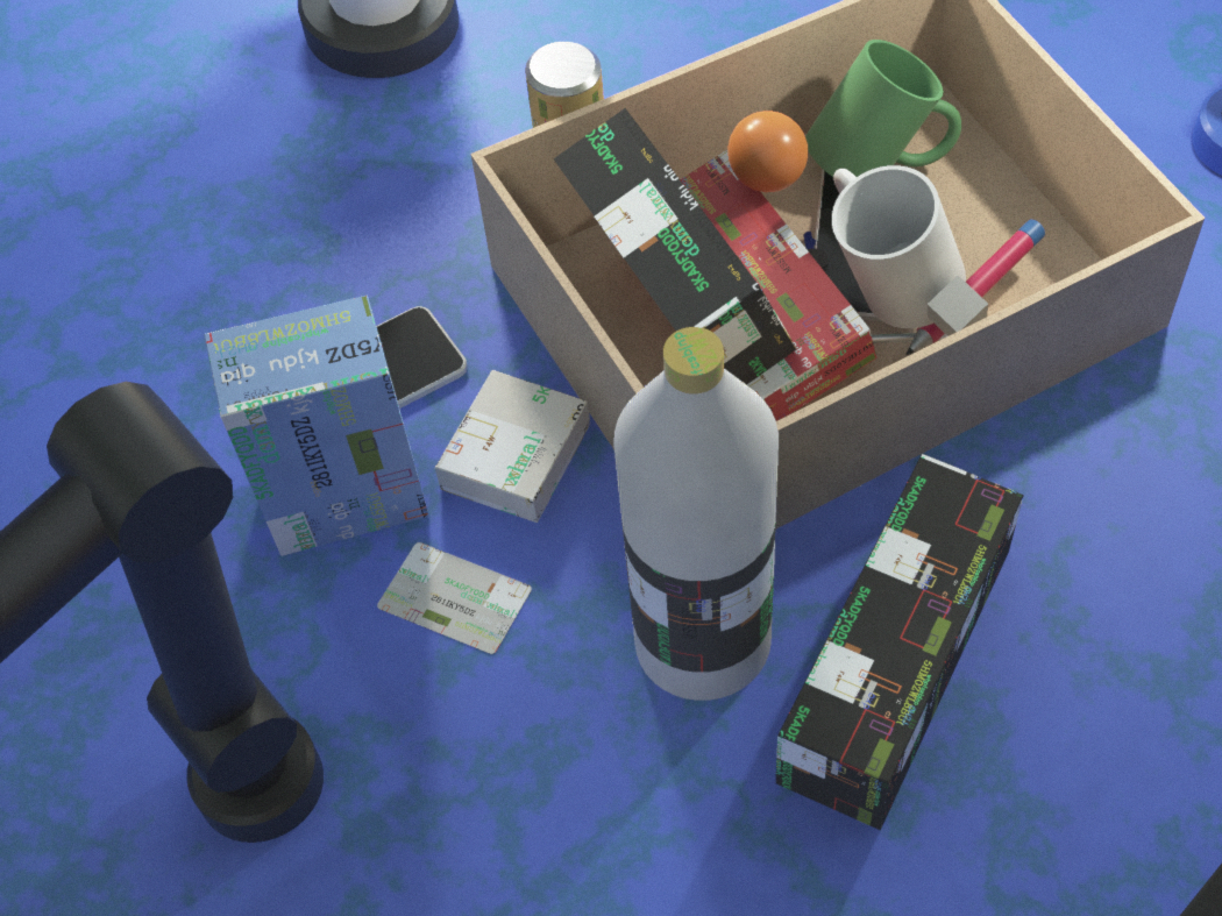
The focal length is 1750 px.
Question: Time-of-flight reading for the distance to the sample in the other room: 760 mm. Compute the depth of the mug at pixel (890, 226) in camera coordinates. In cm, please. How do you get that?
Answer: True size ≈ 7.0 cm
Endpoints: (848, 260), (947, 224)
Size in pixels = √((947 - 848)² + (260 - 224)²) = 105 px
Depth = focal length · true size / size in pixels = 1750 · 7.0 / 105 = 116.7 cm
